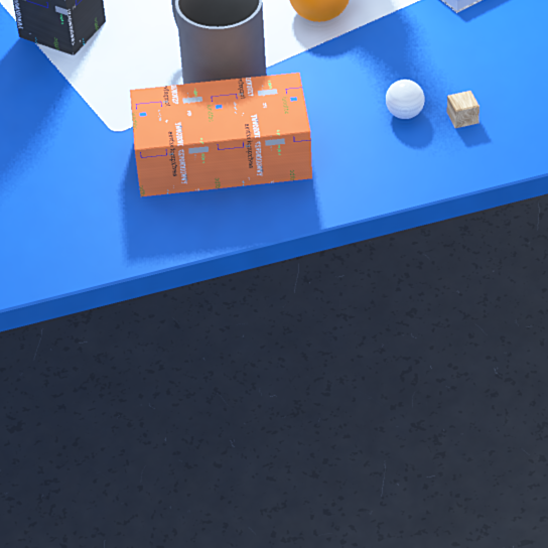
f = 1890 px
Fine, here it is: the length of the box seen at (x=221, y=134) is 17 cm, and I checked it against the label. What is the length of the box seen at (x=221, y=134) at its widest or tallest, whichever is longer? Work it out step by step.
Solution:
True span ≈ 17.0 cm (given)
No estimate is needed, so the answer is 17.0 cm.
